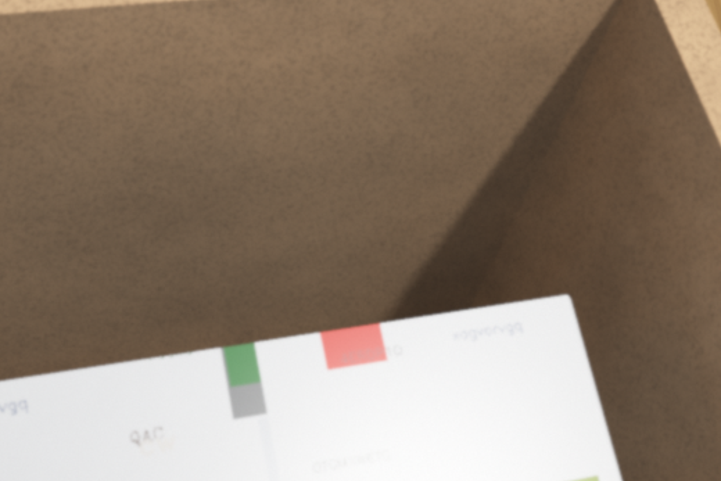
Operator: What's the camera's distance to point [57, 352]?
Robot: 15.8 in
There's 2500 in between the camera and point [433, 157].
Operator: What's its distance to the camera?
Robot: I think there's been a mix-up: it looks like 13.8 in, not 2500 in.
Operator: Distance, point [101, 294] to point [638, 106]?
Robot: 6.7 in
